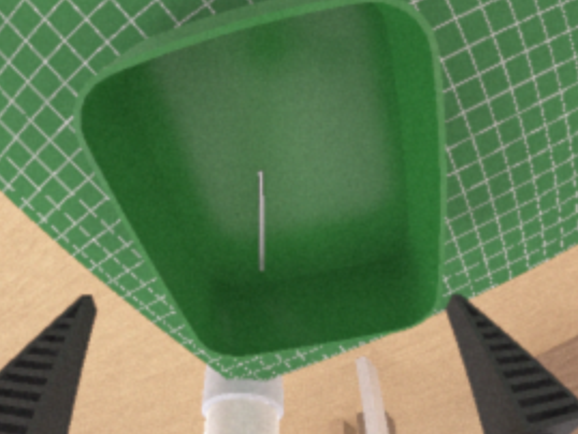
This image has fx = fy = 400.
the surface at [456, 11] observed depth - 7.6 in
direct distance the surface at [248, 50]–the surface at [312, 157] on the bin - 3 in
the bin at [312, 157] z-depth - 9.5 in
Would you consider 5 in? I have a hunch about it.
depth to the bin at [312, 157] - 9.5 in
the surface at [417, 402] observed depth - 89.4 in
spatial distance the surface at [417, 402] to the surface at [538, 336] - 34 in
